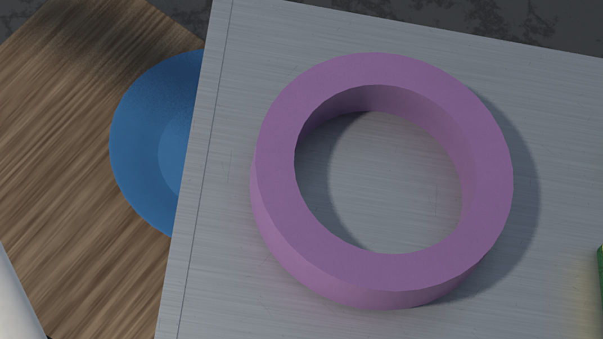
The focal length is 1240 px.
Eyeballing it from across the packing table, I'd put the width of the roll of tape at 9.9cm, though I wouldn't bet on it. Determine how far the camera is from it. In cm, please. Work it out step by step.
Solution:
True size ≈ 10.6 cm
Endpoints: (255, 148), (507, 215)
Size in the image = sqrt((507 - 255)^2 + (215 - 148)^2) = 261 px
Depth = focal length * true size / size in the image = 1240 * 10.6 / 261 = 50.4 cm
